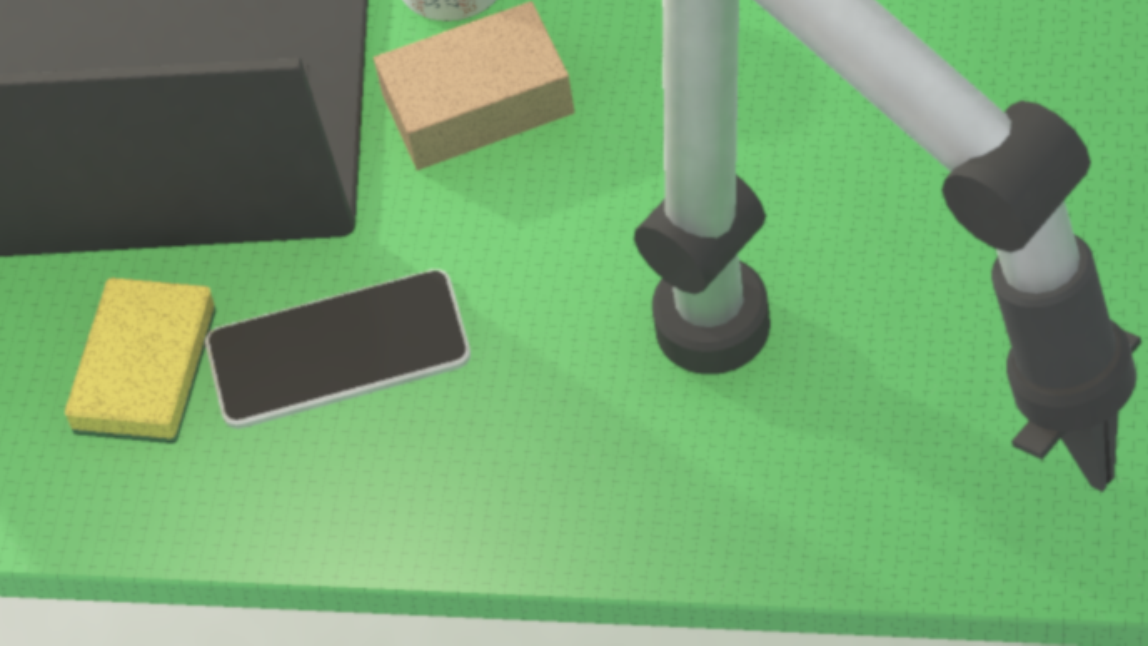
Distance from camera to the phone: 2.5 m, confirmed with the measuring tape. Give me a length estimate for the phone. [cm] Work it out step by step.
Distance = 250.0 cm, as given
Endpoints: (215, 381), (459, 315)
Span in pixels = sqrt((459 - 215)^2 + (381 - 315)^2) = 253 px
Focal length: about 3670 px
Real span = distance * span in pixels / focal length = 250.0 * 253 / 3670 = 17.2 cm
